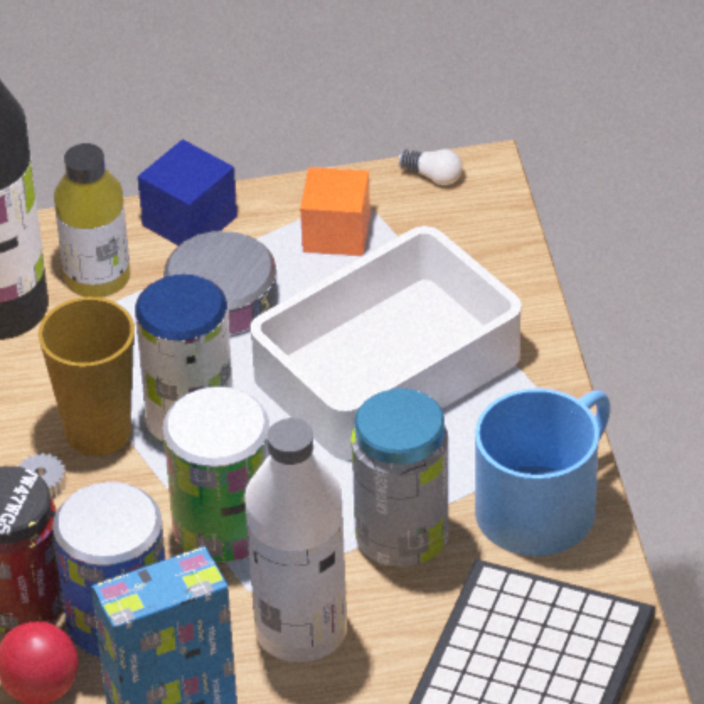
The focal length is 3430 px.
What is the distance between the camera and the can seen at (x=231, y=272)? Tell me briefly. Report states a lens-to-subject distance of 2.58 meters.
You said it's 2.58 meters.

